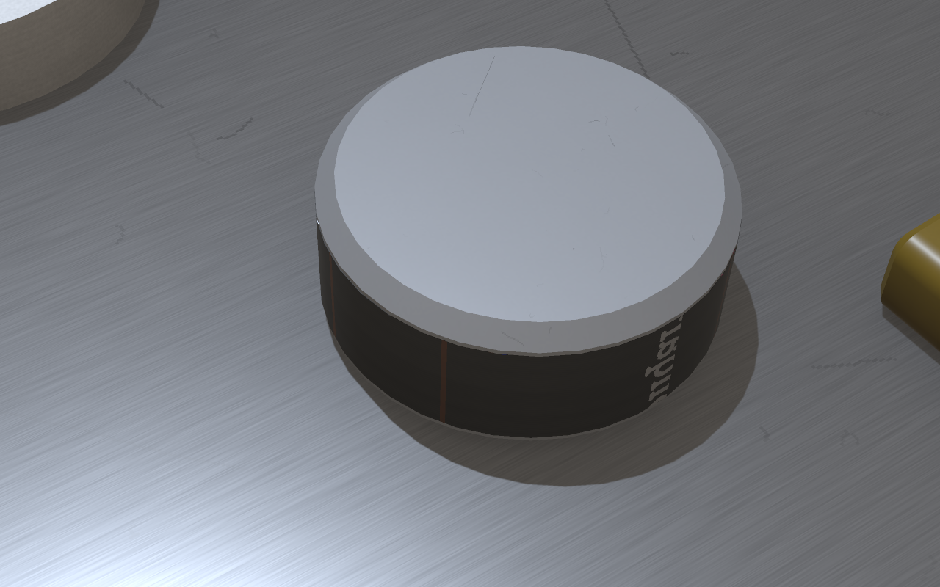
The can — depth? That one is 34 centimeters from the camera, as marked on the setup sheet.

34 centimeters.

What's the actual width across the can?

9 centimeters.

